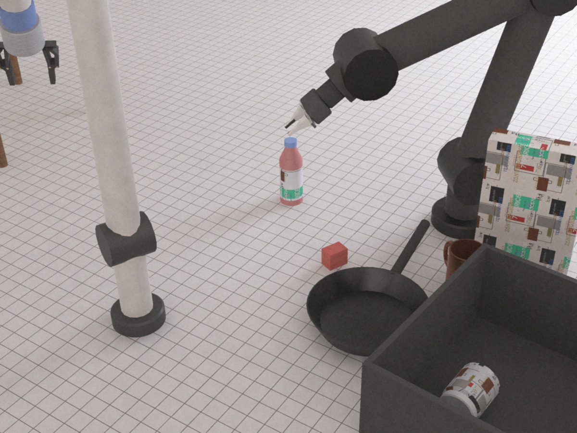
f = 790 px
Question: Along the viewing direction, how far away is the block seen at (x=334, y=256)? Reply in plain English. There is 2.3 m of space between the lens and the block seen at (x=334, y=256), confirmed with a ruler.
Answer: No need to estimate: it's 2.3 m.

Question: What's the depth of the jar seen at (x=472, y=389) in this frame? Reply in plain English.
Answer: Depth: 1.79 m.

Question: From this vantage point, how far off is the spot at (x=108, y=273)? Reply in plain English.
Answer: Depth: 2.33 m.

